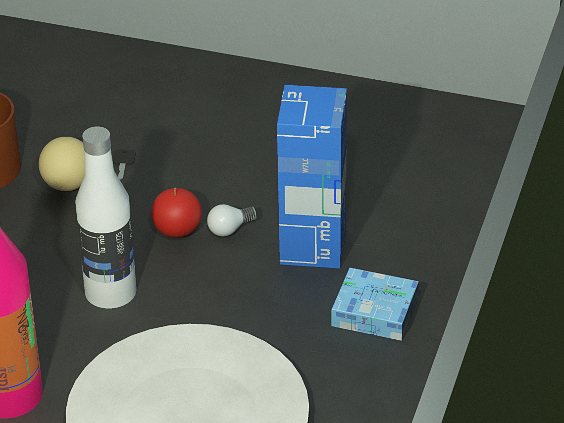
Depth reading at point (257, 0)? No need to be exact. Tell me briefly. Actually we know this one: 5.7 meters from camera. Depth: 5.7 meters.
